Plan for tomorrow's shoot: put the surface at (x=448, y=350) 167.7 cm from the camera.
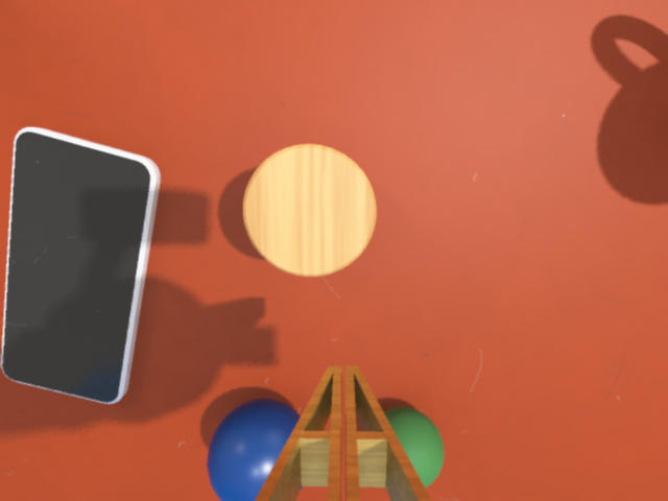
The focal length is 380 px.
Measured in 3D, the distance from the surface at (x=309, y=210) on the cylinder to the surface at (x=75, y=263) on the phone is 15 cm.
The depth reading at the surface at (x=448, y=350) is 22.3 cm.
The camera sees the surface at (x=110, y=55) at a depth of 18.6 cm.
